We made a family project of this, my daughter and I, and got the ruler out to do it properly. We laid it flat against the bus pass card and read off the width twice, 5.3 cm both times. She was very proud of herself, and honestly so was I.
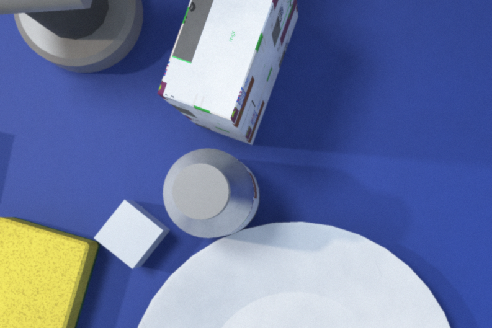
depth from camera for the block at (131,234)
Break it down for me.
True size ≈ 3.3 cm
Edges: (111, 217), (152, 250)
Size in the image = √((152 − 111)² + (250 − 217)²) = 53 px
Focal length ≈ 990 px
Depth = focal length × true size / size in the image = 990 × 3.3 / 53 = 61.6 cm
